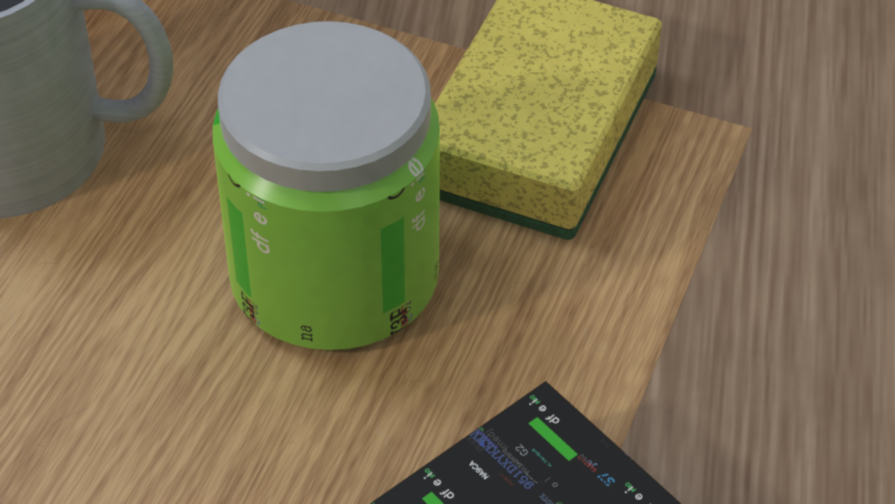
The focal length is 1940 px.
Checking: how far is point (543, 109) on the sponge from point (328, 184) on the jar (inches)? 5.9 inches
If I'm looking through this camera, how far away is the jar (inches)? 27.9 inches or so.
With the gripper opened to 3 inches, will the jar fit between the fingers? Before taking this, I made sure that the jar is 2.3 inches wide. yes
